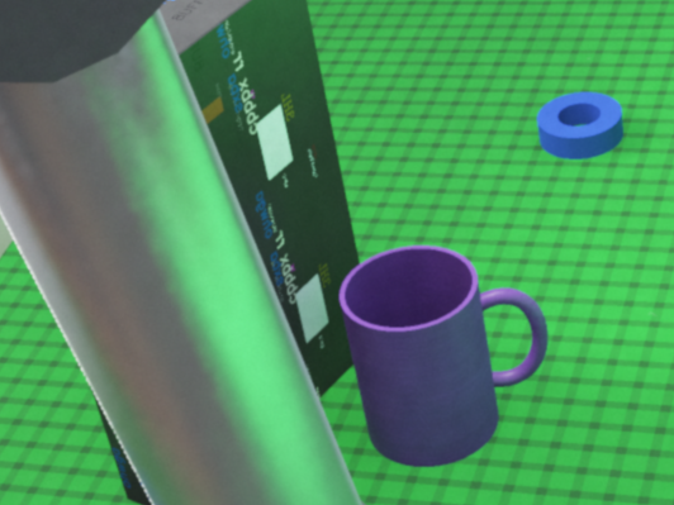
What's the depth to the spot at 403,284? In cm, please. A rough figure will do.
roughly 110cm

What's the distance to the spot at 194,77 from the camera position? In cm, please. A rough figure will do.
roughly 98cm

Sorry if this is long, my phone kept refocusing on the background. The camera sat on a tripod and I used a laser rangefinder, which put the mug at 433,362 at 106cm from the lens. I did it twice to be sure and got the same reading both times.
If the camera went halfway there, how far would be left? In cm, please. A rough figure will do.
53cm

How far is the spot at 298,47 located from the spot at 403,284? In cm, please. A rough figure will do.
roughly 17cm

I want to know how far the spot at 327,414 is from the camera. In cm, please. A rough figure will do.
roughly 116cm

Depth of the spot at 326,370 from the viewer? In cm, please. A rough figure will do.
roughly 117cm

